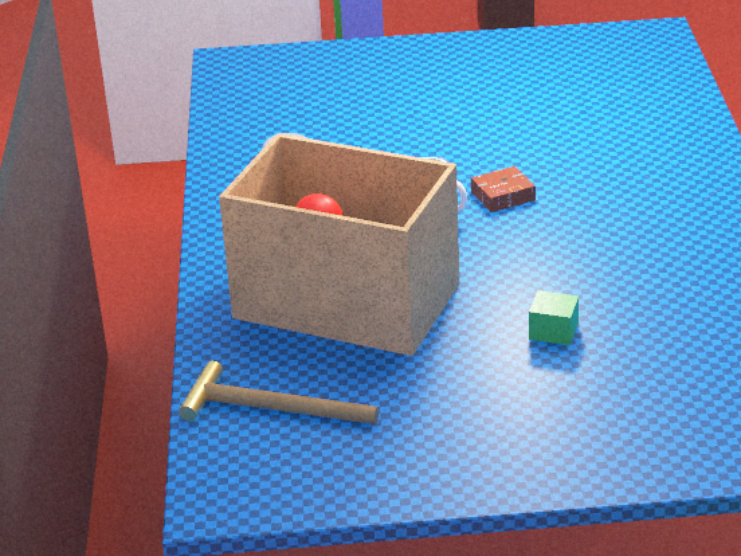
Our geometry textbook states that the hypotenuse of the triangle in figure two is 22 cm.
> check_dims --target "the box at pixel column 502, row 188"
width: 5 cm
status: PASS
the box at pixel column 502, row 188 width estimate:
5 cm.
